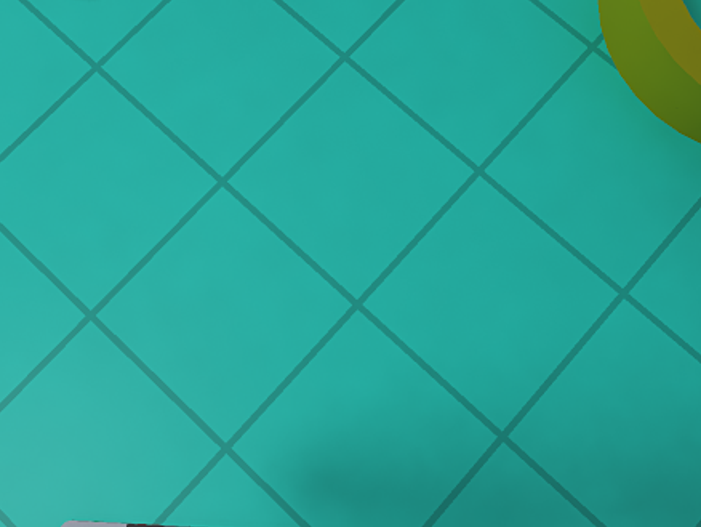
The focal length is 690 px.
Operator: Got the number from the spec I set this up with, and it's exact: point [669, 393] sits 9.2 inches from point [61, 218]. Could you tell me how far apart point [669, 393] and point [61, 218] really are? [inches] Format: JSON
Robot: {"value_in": 9.2}
